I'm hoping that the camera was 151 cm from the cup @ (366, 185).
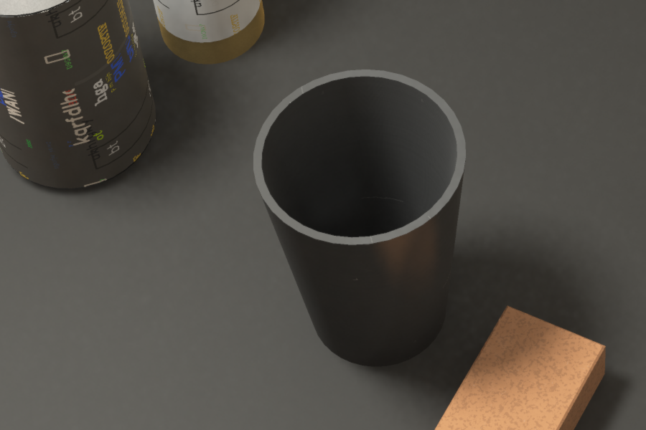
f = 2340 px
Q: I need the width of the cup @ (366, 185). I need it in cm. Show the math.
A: Depth ≈ 81.6 cm
Edge pixels: (265, 204), (455, 228)
Size in pixels = √((455 - 265)² + (228 - 204)²) = 192 px
Physical size = depth × size in pixels / focal length = 81.6 × 192 / 2340 = 6.7 cm
